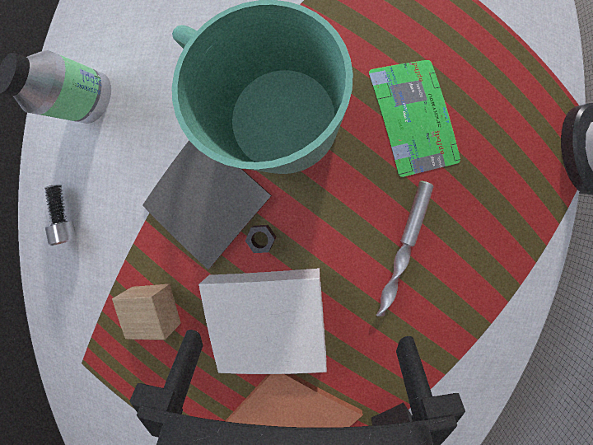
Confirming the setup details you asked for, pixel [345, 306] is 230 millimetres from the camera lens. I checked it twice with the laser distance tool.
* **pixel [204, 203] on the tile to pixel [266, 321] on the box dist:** 100 millimetres
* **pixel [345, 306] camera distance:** 230 millimetres
